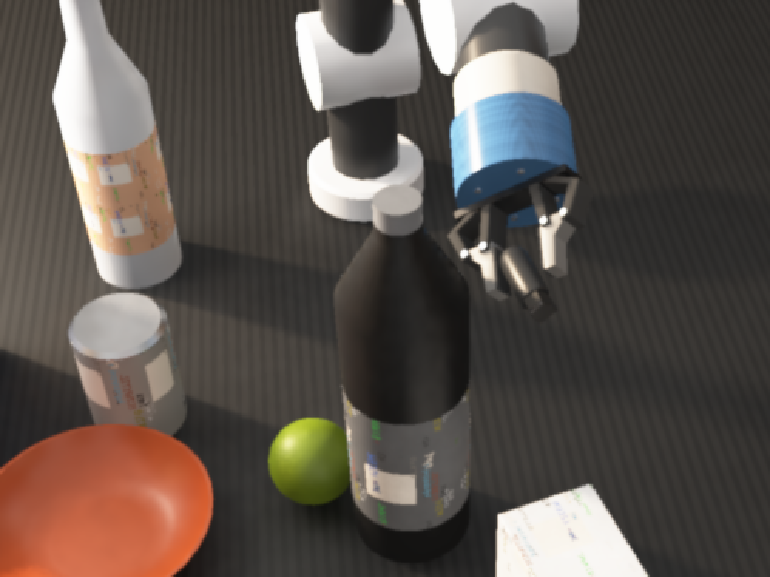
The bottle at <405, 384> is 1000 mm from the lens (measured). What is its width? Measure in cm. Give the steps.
Distance ≈ 100.0 cm, as given
Edge pixels: (341, 373), (468, 373)
Span in the image = 468 − 341 = 127 px
Focal length ≈ 1330 px
Real span = distance × span in the image ÷ focal length = 100.0 × 127 ÷ 1330 = 9.5 cm
